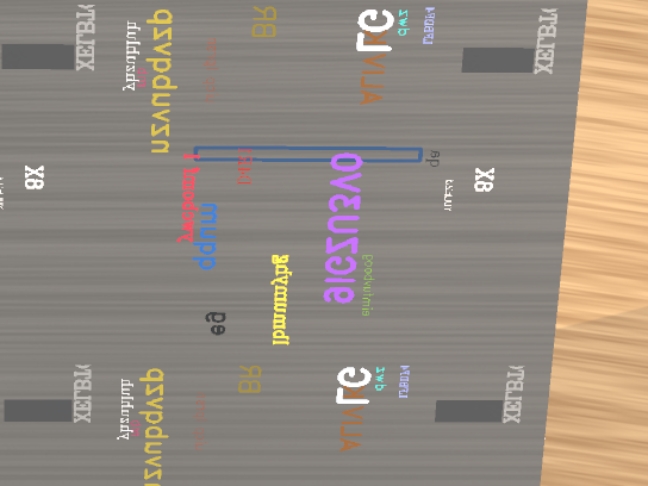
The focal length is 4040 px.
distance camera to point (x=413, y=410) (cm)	85.9
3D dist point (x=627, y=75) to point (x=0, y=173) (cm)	33.2
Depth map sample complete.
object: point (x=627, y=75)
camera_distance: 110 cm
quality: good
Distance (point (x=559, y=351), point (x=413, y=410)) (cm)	15.9
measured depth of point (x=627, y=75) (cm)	110
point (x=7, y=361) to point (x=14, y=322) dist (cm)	1.1
